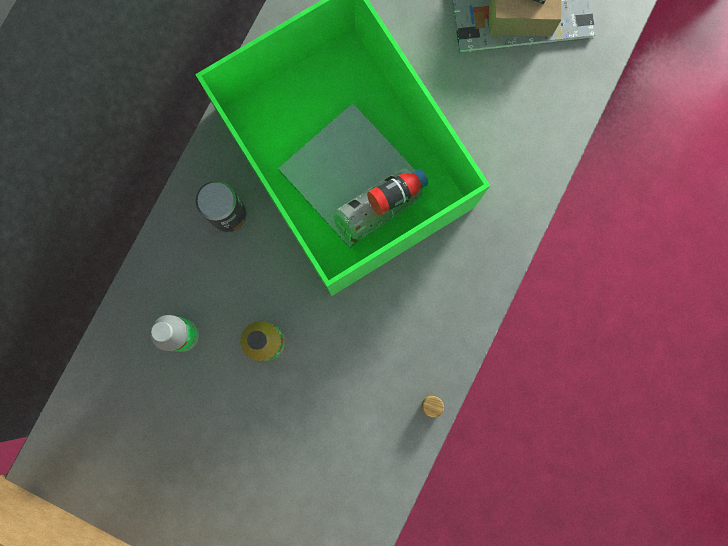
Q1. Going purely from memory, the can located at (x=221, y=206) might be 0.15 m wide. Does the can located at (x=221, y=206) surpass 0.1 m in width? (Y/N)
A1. N

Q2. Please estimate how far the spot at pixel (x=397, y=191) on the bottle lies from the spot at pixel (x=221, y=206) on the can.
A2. 0.29 m

